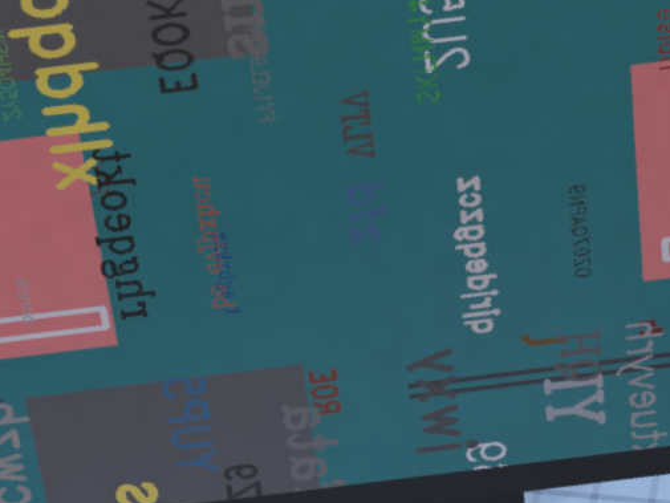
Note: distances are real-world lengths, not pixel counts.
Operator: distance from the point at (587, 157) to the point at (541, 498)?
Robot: The distance is about 282 mm.
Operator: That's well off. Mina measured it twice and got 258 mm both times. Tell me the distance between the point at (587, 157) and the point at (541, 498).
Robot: From what you told me, 258 mm.
